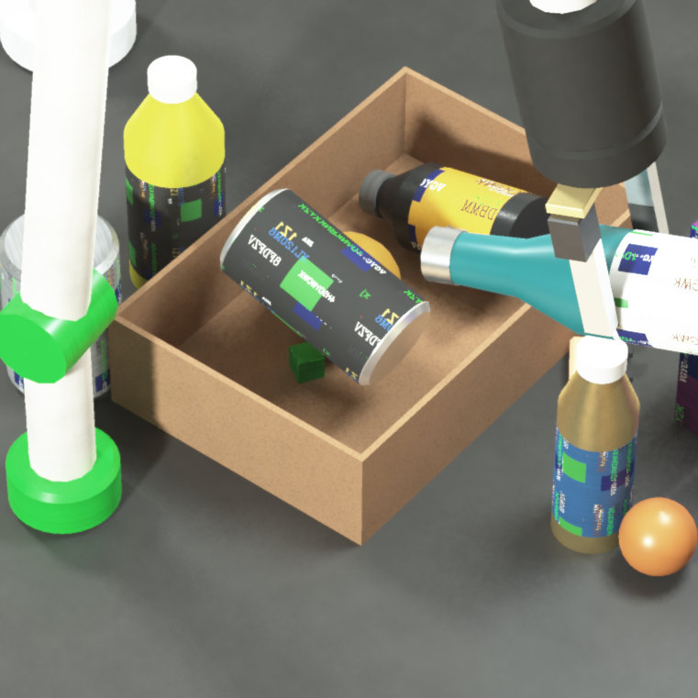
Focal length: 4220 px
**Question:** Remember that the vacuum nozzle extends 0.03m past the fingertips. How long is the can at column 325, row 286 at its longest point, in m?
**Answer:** 0.13m

